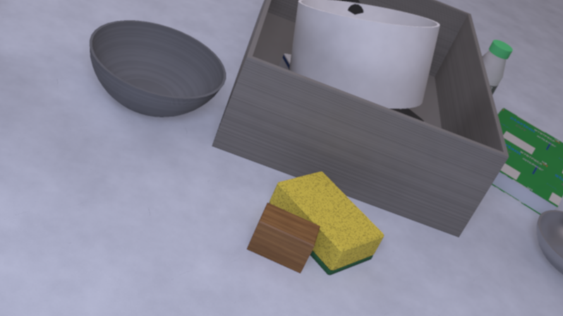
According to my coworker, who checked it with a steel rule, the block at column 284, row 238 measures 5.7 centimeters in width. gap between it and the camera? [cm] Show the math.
Actual size ≈ 5.7 cm (your figure)
Edge pixels: (256, 225), (312, 250)
Apparent size = √((312 − 256)² + (250 − 225)²) = 61 px
Focal length ≈ 790 px
Distance = focal length × actual size / apparent size = 790 × 5.7 / 61 = 73.8 cm
